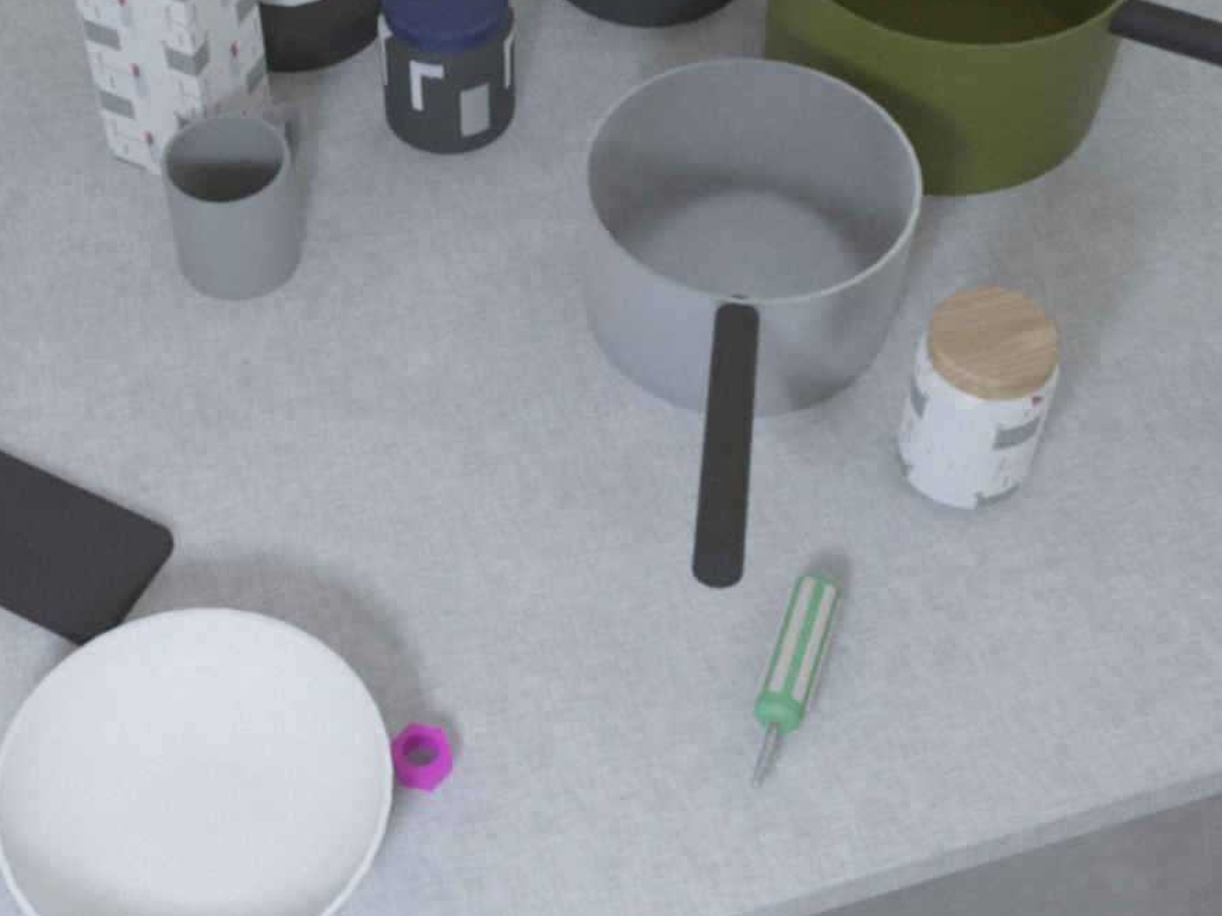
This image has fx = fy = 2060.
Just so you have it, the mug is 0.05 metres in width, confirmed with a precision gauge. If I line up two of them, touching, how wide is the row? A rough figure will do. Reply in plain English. It works out to 0.1 metres.
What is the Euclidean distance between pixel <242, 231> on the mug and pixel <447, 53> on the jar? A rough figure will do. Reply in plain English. Going straight from pixel <242, 231> on the mug to pixel <447, 53> on the jar covers 0.12 metres.
